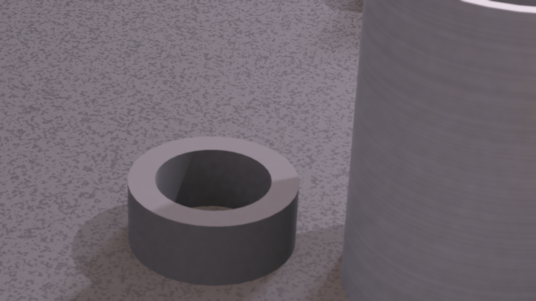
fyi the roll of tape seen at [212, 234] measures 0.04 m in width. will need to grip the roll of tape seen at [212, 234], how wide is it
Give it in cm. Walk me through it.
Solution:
True size = 4.0 cm, as given
Answer: 4.0 cm
